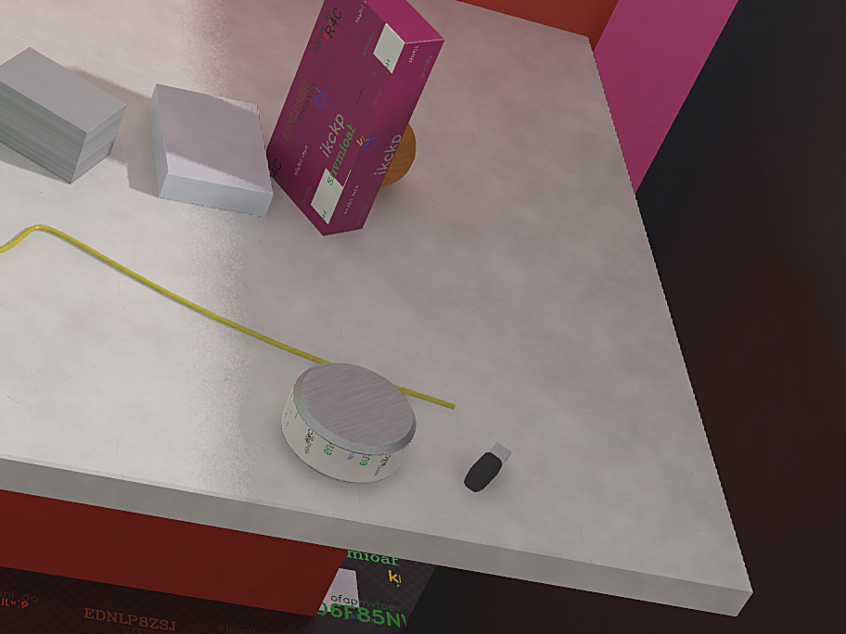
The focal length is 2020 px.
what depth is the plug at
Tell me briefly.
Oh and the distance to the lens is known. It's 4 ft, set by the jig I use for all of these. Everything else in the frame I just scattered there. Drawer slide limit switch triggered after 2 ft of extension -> From what you told me, 4 ft.
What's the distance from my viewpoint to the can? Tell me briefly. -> 4 ft from the camera.
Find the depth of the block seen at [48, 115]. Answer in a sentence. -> It's 4 ft away.
